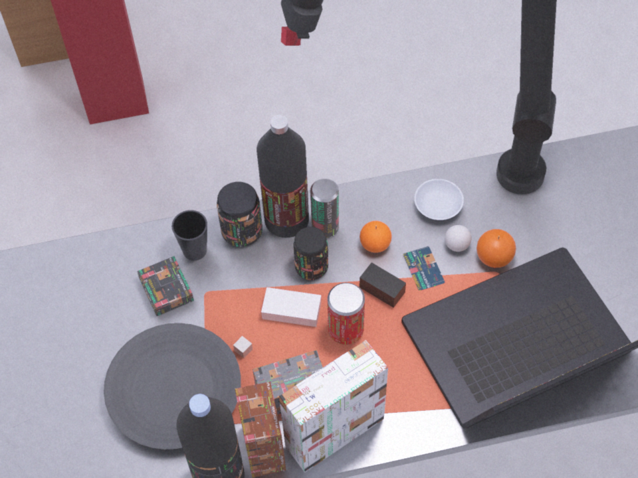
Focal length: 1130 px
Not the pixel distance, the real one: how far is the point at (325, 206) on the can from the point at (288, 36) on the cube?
0.32 m.

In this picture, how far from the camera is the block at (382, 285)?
2.08 m.

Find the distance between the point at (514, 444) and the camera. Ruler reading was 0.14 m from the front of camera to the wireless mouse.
2.85 m.

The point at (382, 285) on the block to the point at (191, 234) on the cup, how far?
0.38 m.

